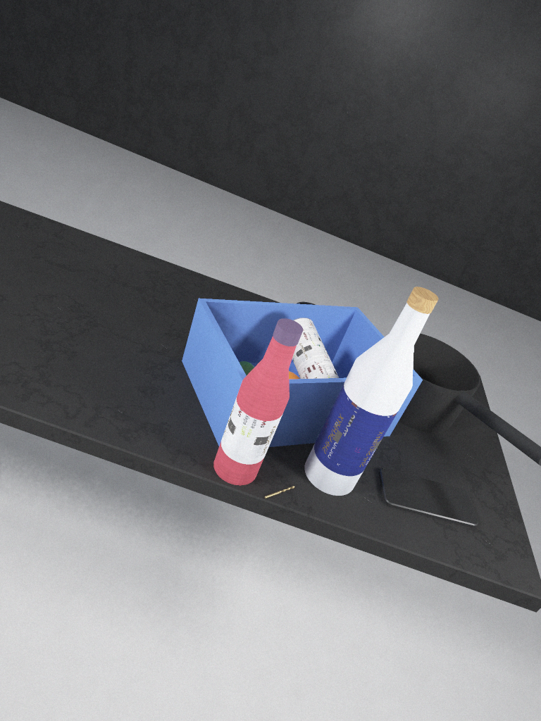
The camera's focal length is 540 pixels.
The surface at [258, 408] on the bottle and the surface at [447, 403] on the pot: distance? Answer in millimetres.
~402 mm.
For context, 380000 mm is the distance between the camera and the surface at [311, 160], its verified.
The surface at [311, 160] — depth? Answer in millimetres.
That 380000 mm doesn't fit this picture. I'd estimate 3810 mm.
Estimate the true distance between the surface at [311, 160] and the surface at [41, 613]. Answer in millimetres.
~3348 mm.
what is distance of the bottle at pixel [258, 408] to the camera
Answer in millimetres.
~624 mm.
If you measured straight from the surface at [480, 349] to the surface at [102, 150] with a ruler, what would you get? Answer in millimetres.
~3006 mm.
